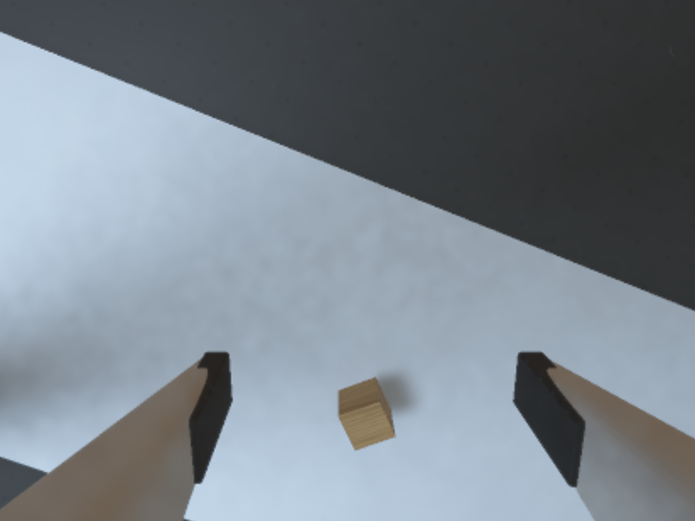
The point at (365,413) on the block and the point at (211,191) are 17.1 cm apart.
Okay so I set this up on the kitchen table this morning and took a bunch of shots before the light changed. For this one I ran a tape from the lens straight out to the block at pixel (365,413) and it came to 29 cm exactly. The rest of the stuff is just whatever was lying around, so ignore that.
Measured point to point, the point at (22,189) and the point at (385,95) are 22.6 cm apart.
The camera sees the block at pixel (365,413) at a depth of 29 cm.
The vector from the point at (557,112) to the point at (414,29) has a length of 9.3 cm.
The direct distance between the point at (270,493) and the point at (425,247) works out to 21.6 cm.
